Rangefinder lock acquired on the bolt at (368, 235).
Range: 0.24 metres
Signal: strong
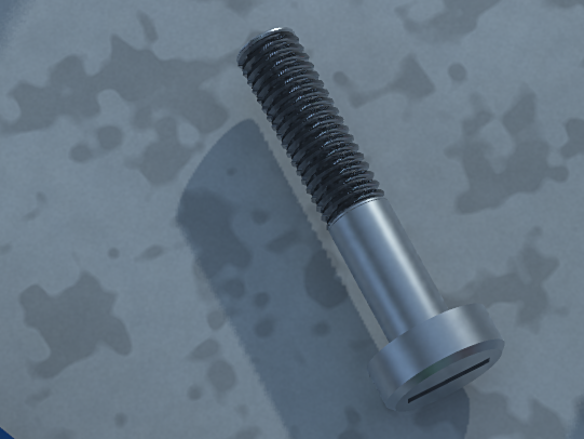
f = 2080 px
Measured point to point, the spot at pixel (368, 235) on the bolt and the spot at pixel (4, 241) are 0.05 metres apart.
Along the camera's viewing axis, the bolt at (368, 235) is 0.24 metres out.
